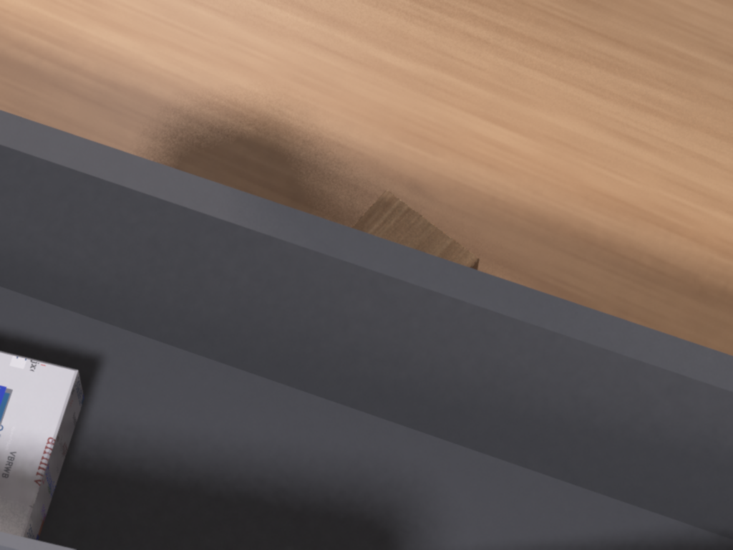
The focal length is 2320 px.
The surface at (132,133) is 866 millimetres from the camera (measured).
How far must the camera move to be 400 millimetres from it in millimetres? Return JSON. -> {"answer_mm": 466}
